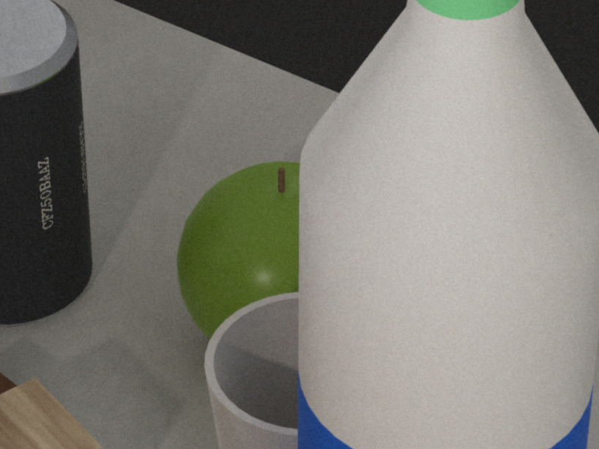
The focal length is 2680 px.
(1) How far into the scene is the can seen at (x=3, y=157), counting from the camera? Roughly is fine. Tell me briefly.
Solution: Looks like 98 cm.
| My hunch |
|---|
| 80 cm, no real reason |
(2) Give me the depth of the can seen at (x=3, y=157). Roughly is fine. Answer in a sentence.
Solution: I'd say 98 cm.
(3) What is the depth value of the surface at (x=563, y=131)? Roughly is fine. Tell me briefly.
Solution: About 72 cm from the camera.
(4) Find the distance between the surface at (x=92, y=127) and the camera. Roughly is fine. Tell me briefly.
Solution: Somewhere near 114 cm.
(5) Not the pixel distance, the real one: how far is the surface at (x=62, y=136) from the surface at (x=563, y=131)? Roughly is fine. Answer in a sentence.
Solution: The distance is about 31 cm.
